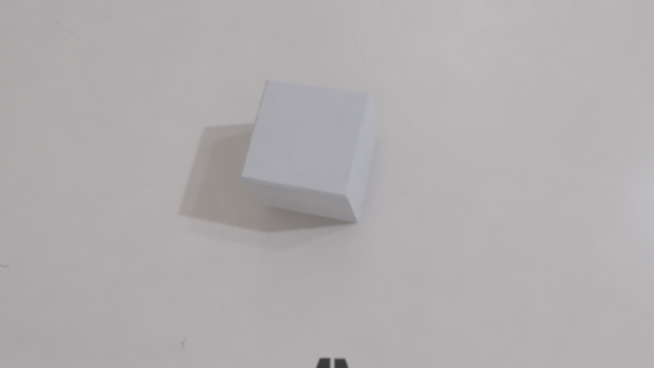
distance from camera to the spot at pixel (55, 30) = 0.312 metres
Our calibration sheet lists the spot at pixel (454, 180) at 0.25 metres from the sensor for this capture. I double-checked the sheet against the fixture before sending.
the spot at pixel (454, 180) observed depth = 0.25 metres
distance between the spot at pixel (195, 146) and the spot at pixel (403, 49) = 0.12 metres
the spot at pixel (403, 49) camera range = 0.273 metres
